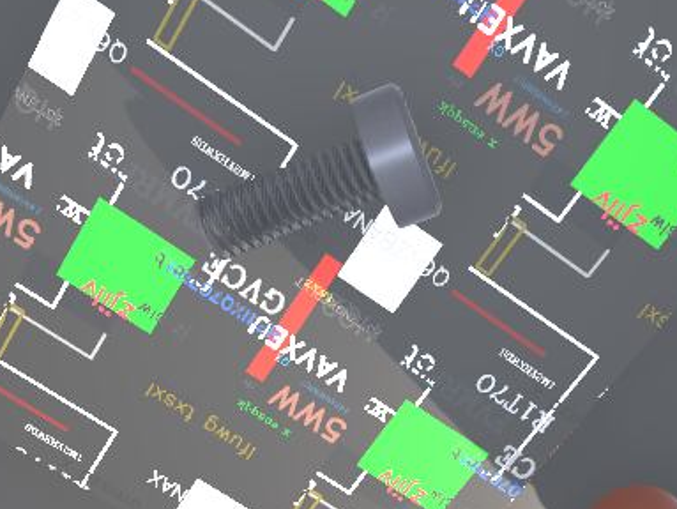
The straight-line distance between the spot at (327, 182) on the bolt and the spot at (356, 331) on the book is 4.6cm.
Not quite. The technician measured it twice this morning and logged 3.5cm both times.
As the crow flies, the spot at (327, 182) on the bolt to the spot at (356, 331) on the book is 3.5cm.
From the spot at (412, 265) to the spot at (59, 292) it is 7.2cm.
